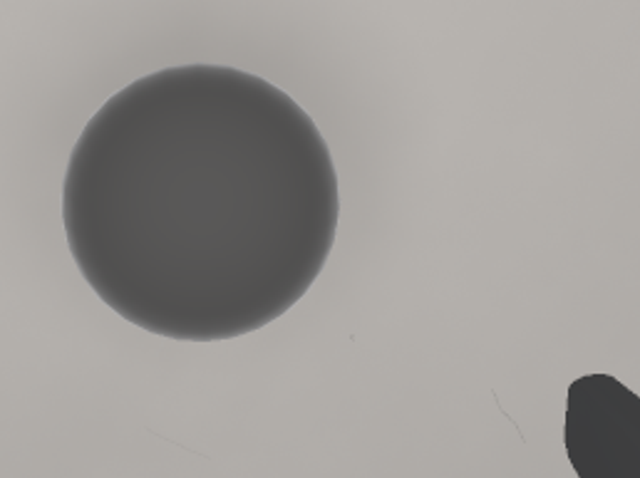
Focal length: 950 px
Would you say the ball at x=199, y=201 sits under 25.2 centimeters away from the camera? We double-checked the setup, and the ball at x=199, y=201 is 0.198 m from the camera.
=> yes
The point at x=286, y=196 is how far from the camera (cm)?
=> approximately 20.6 centimeters
